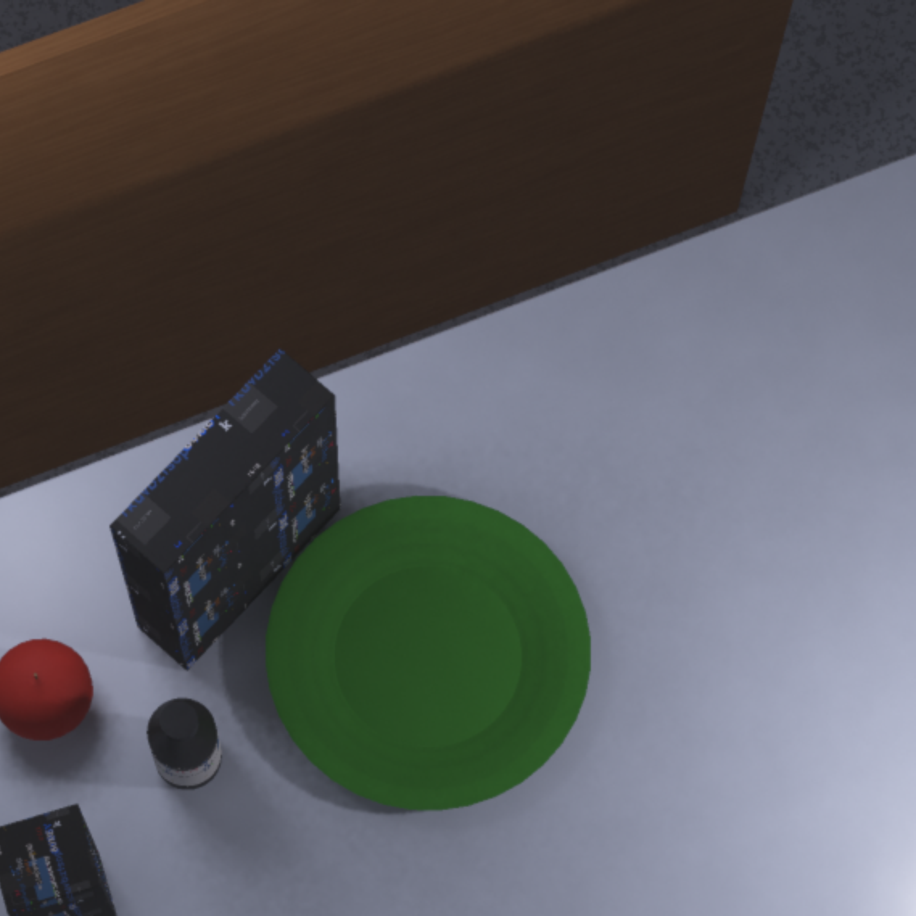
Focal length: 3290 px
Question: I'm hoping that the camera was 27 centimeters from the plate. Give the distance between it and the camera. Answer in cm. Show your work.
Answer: Real span ~ 26.7 cm
Edge pixels: (266, 652), (590, 652)
Apparent span = 590 - 266 = 324 px
Depth = focal length * real span / apparent span = 3290 * 26.7 / 324 = 271.1 cm
